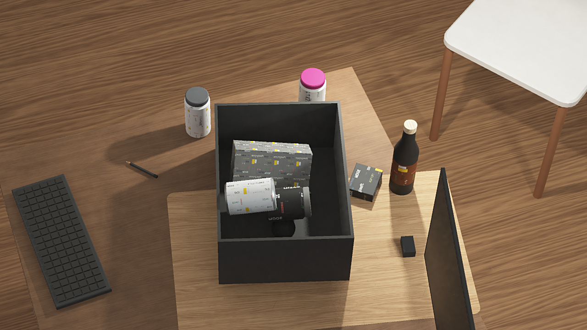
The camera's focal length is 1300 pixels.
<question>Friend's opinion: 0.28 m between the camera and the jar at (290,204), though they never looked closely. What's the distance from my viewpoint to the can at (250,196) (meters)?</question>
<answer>2.9 m</answer>
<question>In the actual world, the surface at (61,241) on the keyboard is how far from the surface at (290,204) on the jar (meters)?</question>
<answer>0.54 m</answer>
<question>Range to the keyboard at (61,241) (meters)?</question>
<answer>3.02 m</answer>
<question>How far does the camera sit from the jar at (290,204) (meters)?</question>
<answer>2.97 m</answer>
